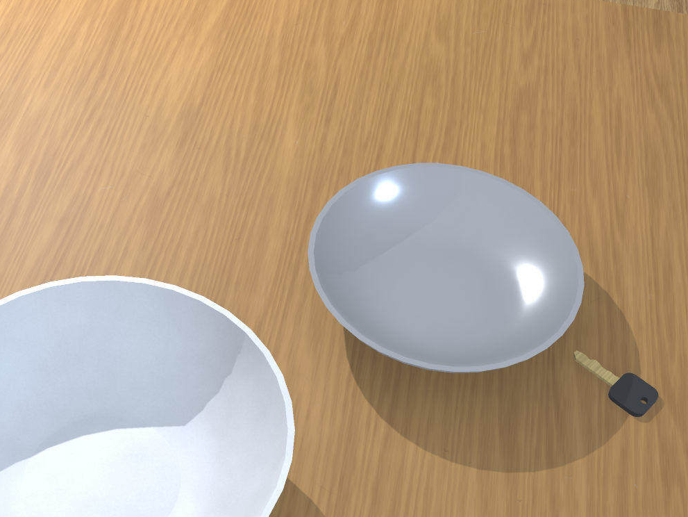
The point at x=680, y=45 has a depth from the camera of 0.778 metres.
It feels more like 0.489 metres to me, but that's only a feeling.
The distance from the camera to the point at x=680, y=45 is 0.778 metres.
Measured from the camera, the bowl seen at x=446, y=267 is 0.621 metres away.
